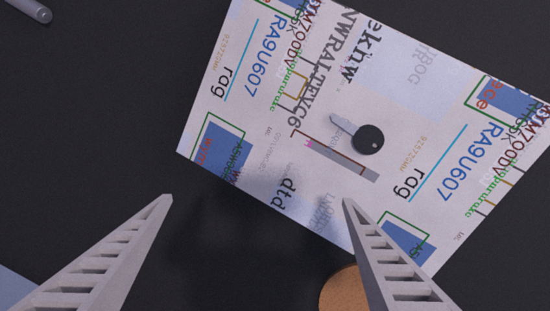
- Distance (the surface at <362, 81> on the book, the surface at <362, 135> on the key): 0.034 m
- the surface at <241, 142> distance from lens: 0.206 m
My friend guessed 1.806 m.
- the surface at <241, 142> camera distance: 0.206 m
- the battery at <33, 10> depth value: 0.239 m
